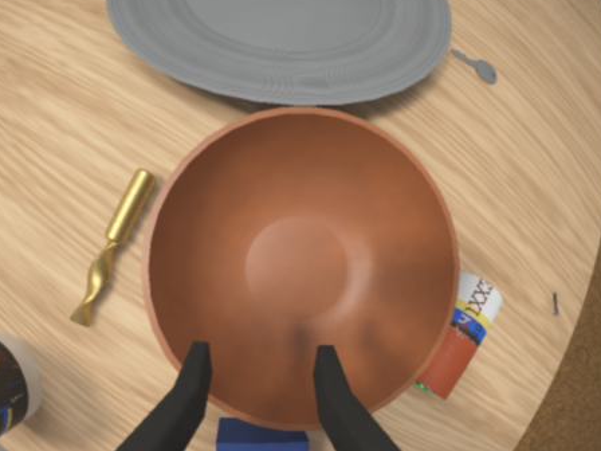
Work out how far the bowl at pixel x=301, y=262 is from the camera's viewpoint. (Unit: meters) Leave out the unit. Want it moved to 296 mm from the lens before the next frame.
0.161
